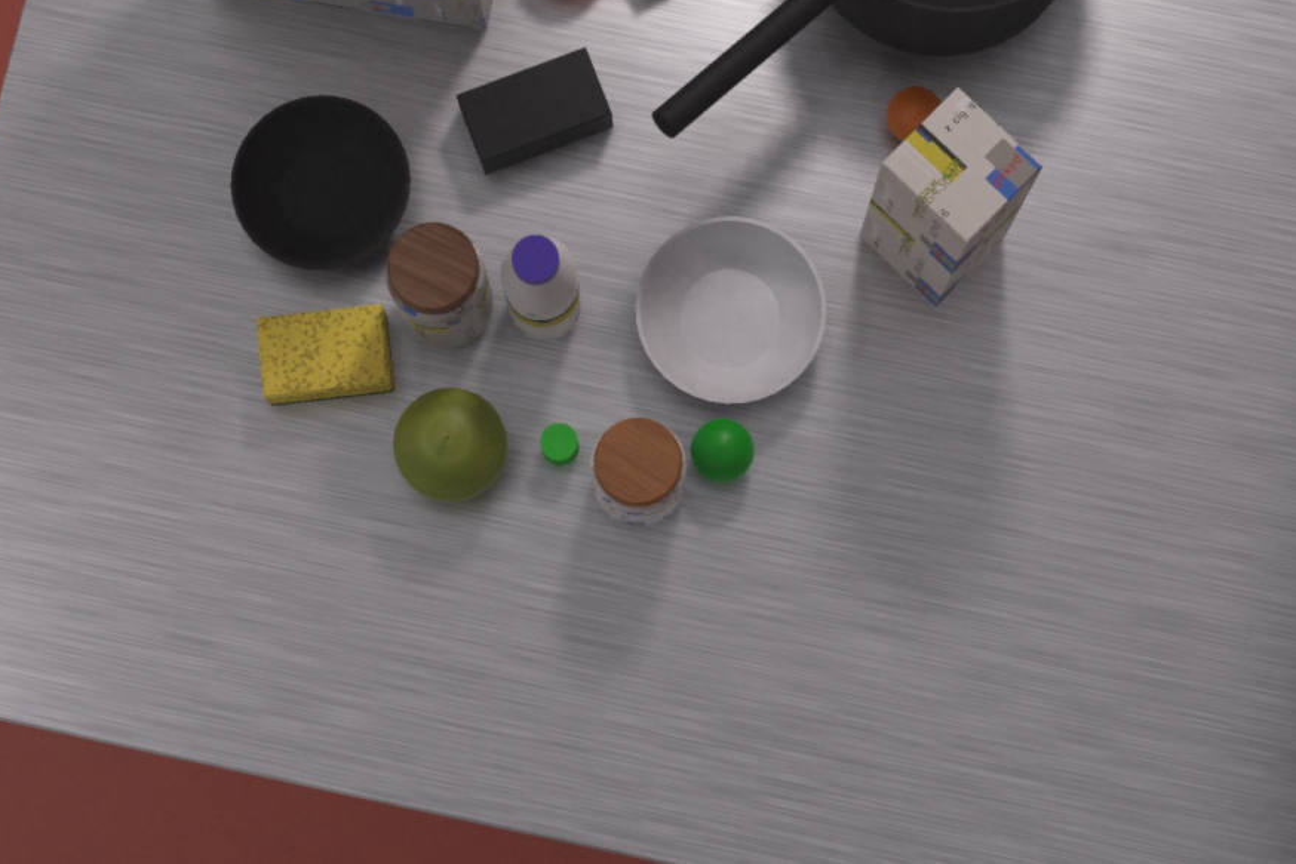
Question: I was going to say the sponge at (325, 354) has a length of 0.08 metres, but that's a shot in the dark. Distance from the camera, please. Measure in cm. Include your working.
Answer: Real size ≈ 8.7 cm
Opposite edges: (259, 362), (389, 347)
Size in the image = √((389 - 259)² + (362 - 347)²) = 131 px
Focal length ≈ 2840 px
Distance = focal length × real size / size in the image = 2840 × 8.7 / 131 = 188.6 cm
